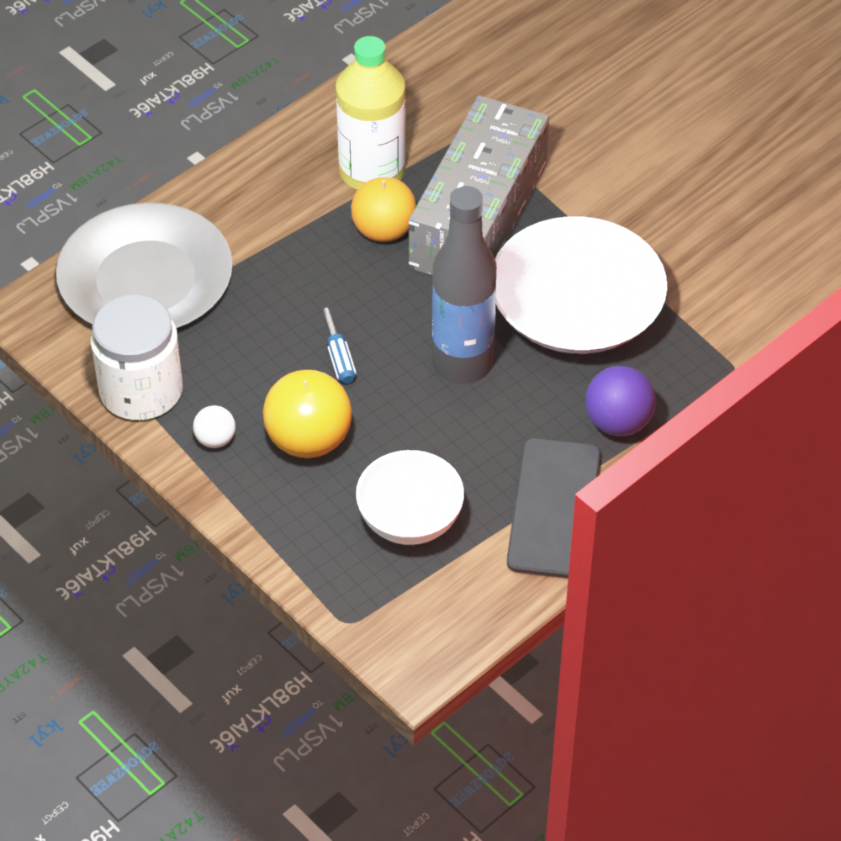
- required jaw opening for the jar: 0.08 m
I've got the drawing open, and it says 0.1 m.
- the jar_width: 0.1 m
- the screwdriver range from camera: 3 m
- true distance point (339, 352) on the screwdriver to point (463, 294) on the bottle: 0.21 m
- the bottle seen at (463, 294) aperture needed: 0.07 m
